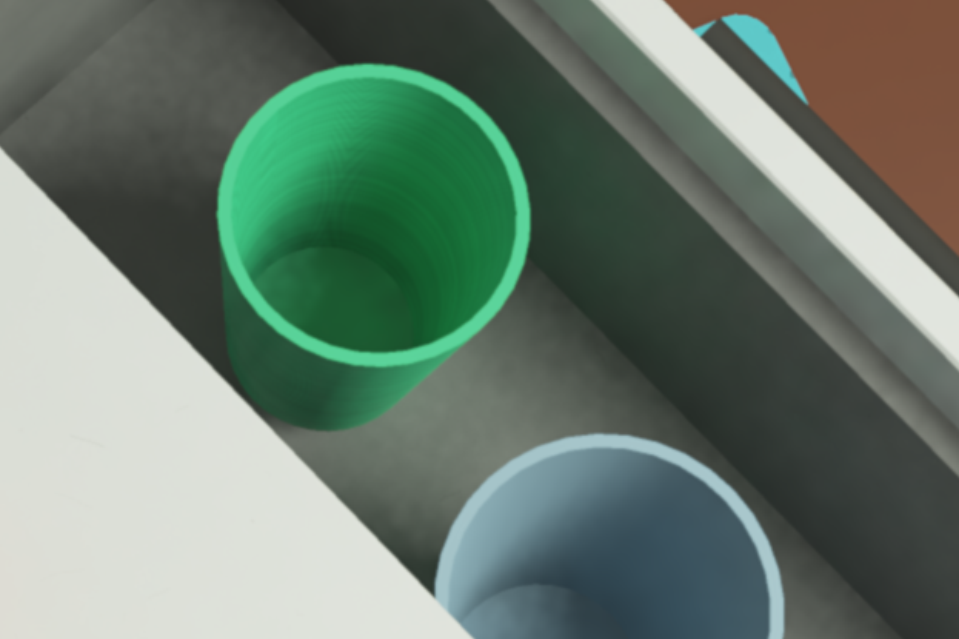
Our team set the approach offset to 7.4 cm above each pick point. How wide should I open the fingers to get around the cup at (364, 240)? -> Approx. 7.2 cm
